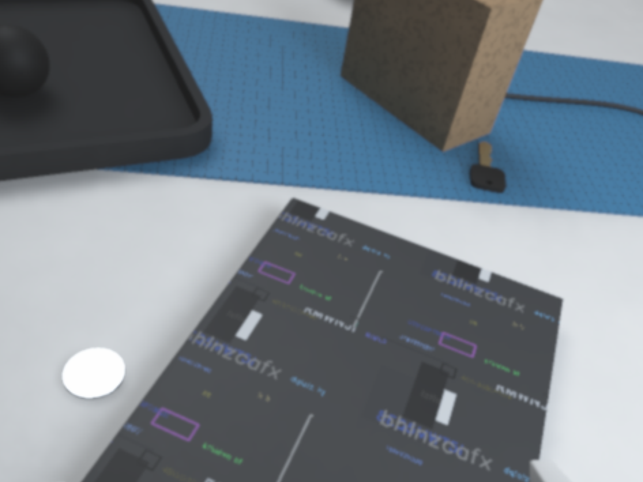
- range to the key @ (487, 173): 37.5 centimetres
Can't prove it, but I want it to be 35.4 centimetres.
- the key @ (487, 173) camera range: 37.5 centimetres
